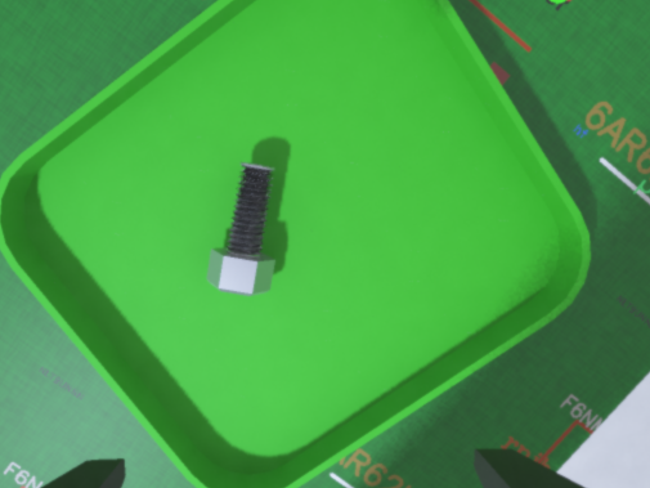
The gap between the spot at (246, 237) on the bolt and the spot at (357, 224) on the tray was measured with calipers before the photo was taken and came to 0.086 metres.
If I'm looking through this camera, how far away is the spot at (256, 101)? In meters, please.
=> Along the camera's viewing axis, the spot at (256, 101) is 0.403 metres out.
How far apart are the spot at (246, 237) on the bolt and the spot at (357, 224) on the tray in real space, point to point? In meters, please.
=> Going straight from the spot at (246, 237) on the bolt to the spot at (357, 224) on the tray covers 0.086 metres.
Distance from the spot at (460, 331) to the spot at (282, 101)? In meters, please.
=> A straight line from the spot at (282, 101) to the spot at (460, 331) would be 0.219 metres long.
